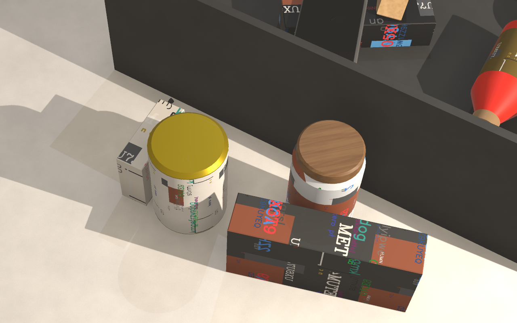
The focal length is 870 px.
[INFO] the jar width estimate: 6 cm
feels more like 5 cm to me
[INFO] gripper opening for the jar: 6 cm
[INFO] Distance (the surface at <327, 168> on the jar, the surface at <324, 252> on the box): 8 cm
